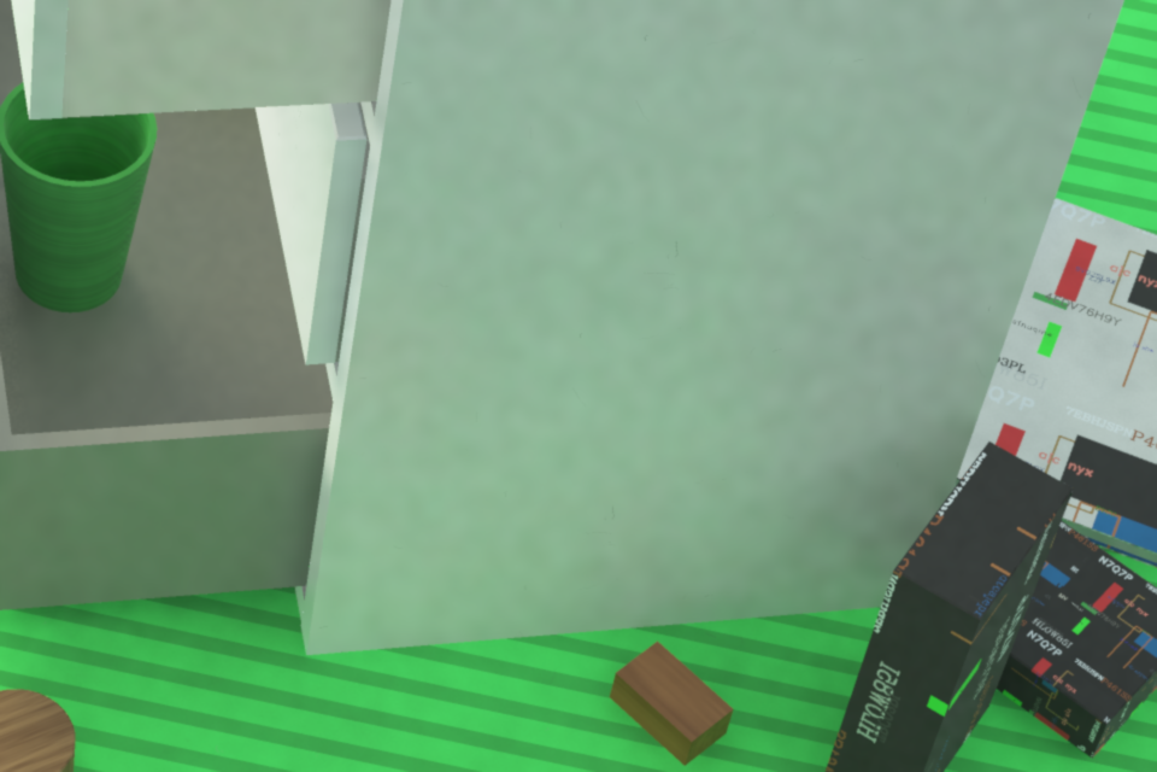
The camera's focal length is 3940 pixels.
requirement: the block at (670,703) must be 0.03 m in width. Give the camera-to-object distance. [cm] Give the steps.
Real span: about 3.2 cm
Endpoints: (646, 729), (695, 676)
Span in pixels = sqrt((695 - 646)^2 + (729 - 676)^2) = 72 px
Depth = focal length * real span / span in pixels = 3940 * 3.2 / 72 = 175.1 cm
